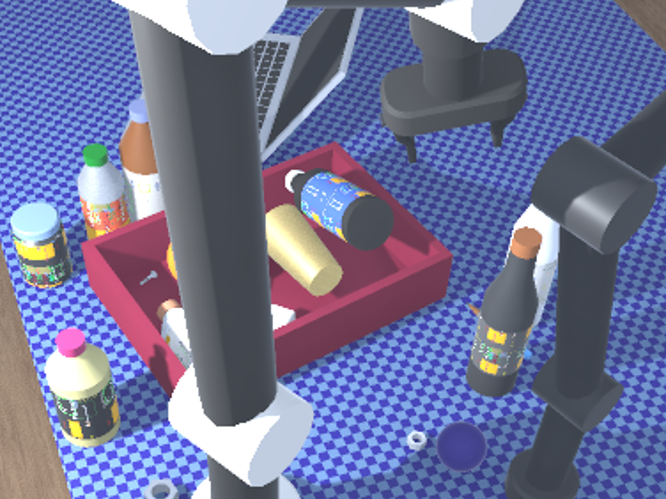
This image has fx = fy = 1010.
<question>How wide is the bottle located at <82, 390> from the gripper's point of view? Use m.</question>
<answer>0.065 metres.</answer>
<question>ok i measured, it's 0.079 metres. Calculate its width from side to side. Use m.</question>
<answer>0.079 metres.</answer>
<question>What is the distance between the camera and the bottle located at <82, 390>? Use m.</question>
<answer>1.295 metres.</answer>
